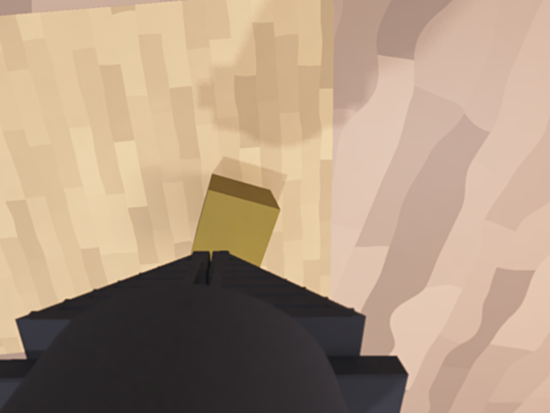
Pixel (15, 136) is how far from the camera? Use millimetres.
208
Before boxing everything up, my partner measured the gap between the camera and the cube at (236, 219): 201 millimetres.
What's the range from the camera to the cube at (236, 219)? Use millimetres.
201
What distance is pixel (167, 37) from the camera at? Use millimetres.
203
